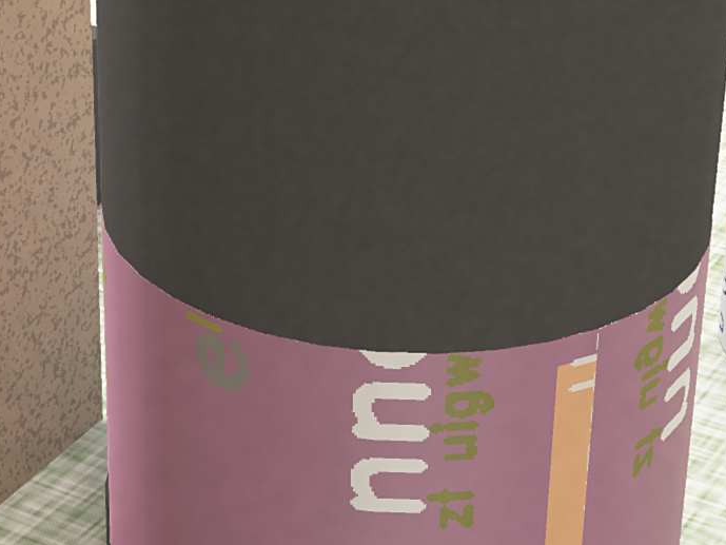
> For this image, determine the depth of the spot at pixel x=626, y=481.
0.33 metres, roughly.
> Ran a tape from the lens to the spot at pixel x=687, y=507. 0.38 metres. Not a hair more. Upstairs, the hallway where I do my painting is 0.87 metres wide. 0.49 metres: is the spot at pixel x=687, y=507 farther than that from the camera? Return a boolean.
false
